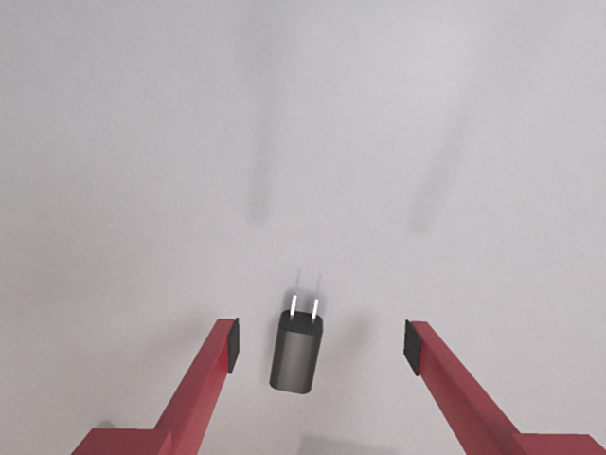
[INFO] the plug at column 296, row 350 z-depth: 8.2 in.
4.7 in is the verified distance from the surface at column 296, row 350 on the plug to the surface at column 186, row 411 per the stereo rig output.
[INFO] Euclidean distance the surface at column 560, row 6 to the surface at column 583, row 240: 5.1 in.
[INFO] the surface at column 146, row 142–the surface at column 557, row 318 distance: 10.9 in.
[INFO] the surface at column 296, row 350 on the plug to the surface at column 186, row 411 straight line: 4.7 in.
